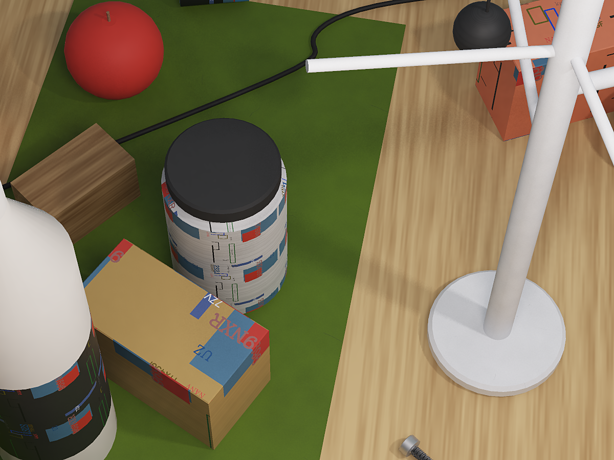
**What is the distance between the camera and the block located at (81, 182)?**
The scene depth at the block located at (81, 182) is 107 cm.

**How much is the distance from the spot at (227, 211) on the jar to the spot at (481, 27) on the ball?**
Measured point to point, the spot at (227, 211) on the jar and the spot at (481, 27) on the ball are 21 cm apart.

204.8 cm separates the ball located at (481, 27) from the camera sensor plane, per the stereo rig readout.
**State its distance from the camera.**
The depth of the ball located at (481, 27) is 204.8 cm.

